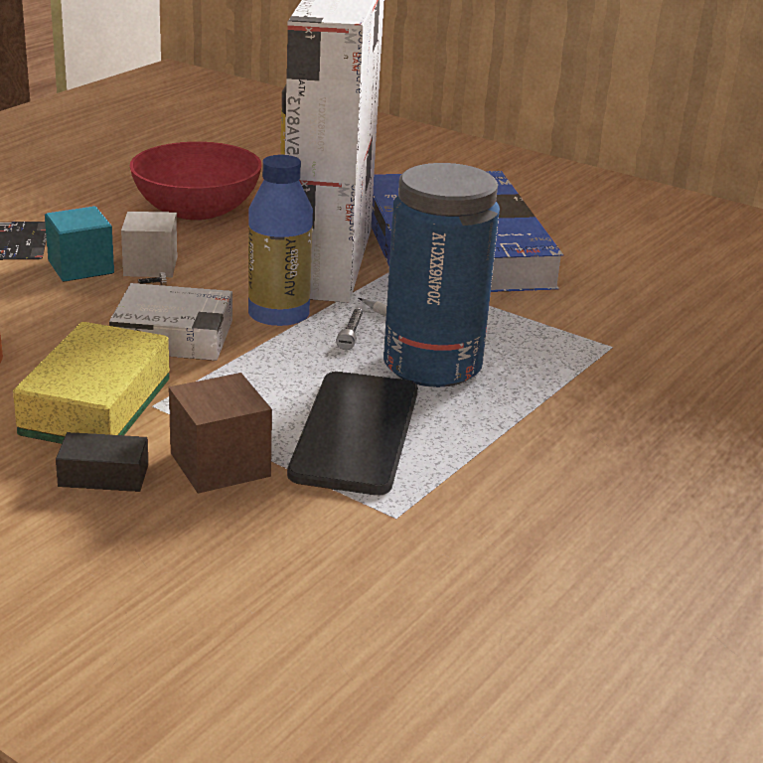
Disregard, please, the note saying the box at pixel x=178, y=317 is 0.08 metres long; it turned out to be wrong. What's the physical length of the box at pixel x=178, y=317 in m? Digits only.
0.09
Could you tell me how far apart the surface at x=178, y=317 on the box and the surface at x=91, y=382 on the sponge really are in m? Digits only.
0.13
